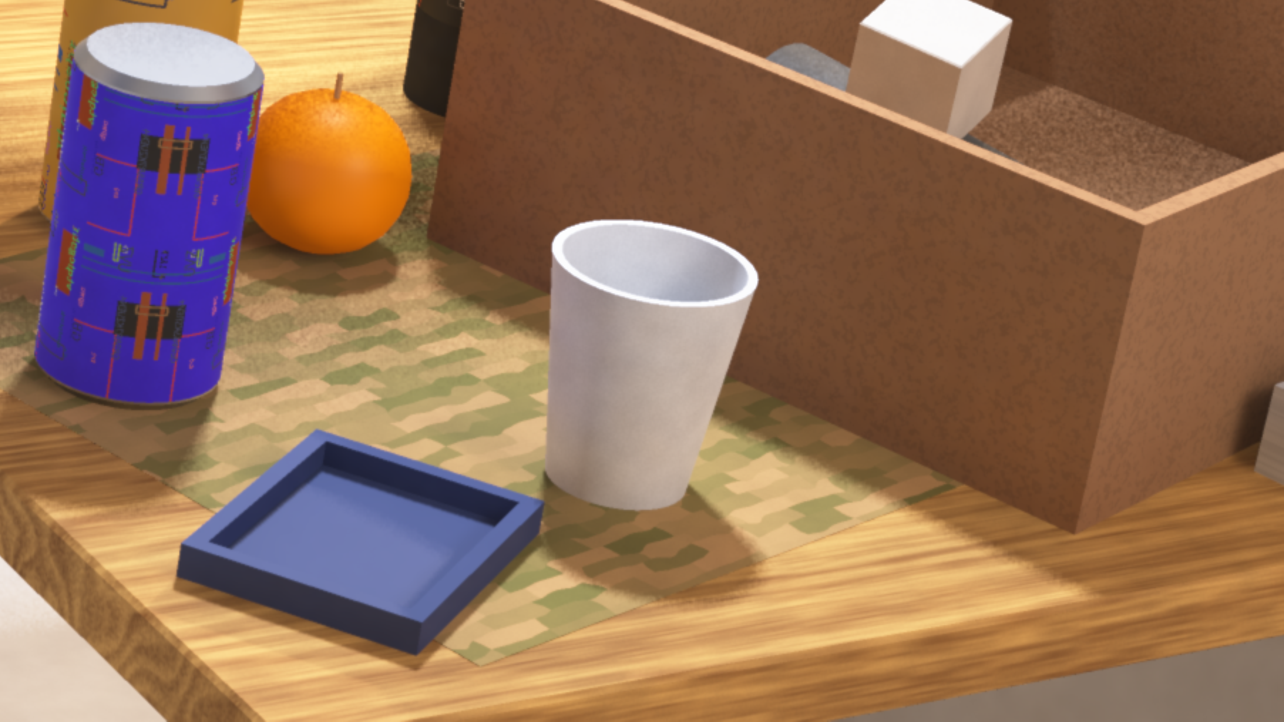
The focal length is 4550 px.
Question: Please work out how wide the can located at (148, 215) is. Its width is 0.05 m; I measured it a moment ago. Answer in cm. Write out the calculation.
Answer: Real size: about 5.0 cm (given)
Answer: 5.0 cm
